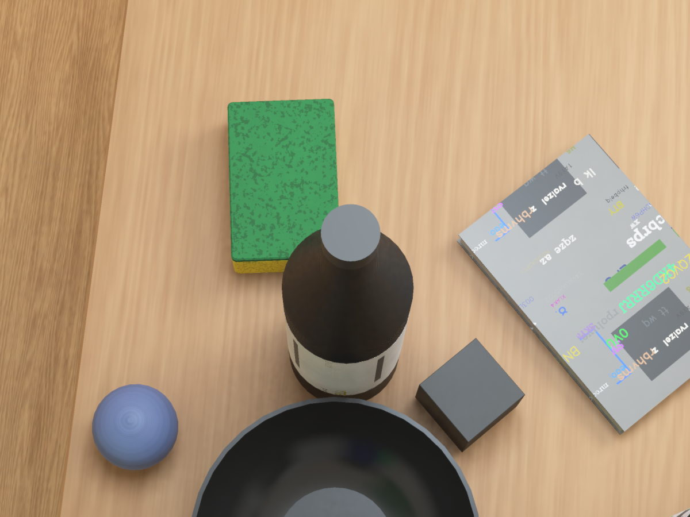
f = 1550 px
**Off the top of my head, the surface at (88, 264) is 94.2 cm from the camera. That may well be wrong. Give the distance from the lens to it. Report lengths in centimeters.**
170.9

